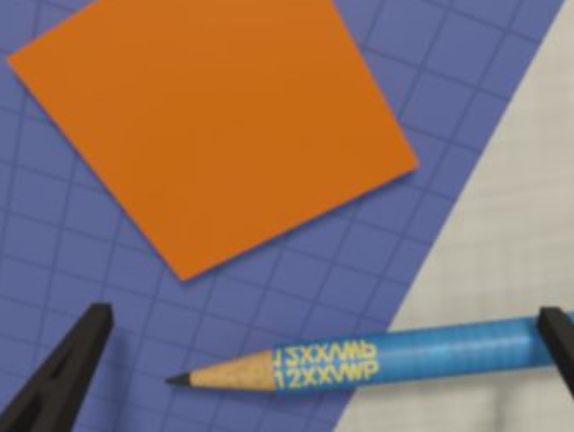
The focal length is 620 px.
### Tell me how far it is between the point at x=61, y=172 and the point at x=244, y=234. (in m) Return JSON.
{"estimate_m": 0.036}

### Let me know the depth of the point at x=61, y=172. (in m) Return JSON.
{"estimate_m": 0.117}

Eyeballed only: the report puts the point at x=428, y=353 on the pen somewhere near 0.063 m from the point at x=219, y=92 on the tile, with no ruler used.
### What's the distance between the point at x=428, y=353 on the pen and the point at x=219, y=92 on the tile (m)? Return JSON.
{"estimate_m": 0.066}

